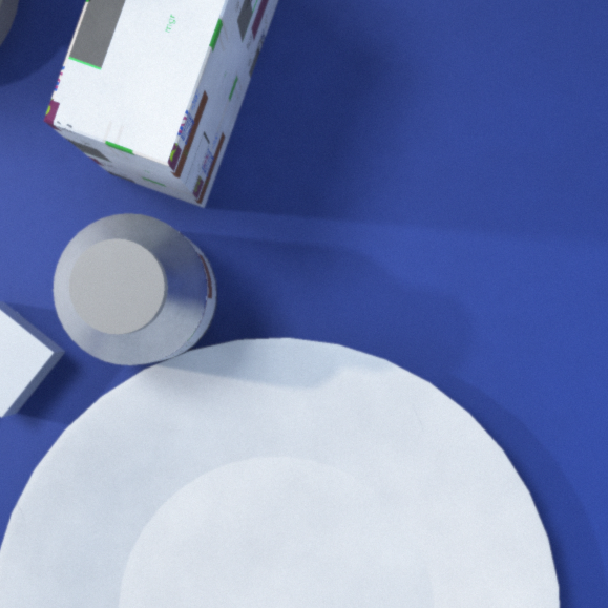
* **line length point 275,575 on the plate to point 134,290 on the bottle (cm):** 16.2
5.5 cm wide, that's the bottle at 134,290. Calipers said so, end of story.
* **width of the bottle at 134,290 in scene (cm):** 5.5
